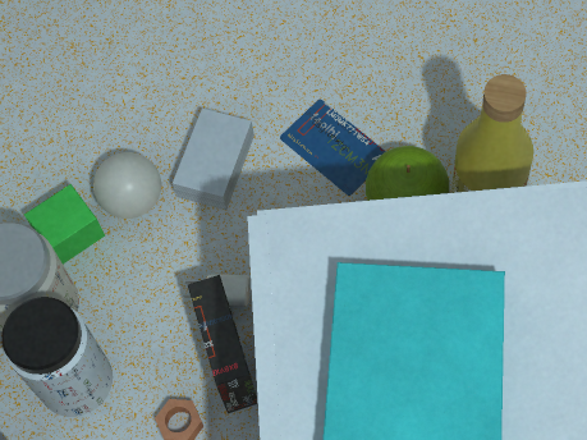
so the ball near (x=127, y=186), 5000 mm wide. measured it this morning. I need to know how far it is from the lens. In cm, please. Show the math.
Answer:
5000 mm can't be right, so I'll go by the picture.
Actual size ≈ 5.5 cm
Opposite edges: (93, 185), (160, 185)
Size in the image = 160 − 93 = 67 px
Focal length ≈ 1310 px
Depth = focal length × actual size ÷ size in the image = 1310 × 5.5 ÷ 67 = 107.5 cm
